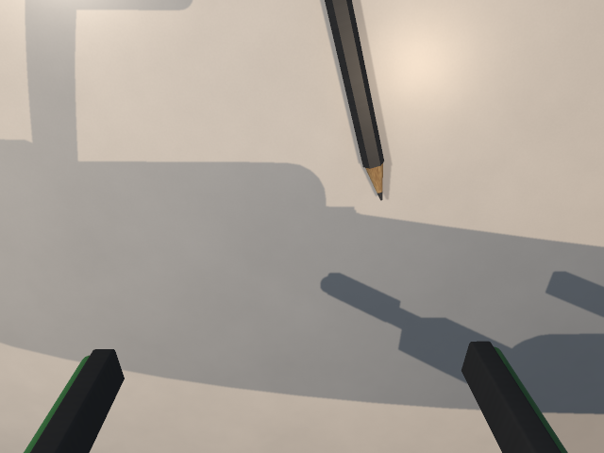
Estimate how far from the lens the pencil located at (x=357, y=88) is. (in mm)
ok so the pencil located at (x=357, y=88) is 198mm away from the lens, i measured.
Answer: 198mm
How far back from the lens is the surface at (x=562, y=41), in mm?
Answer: 197mm
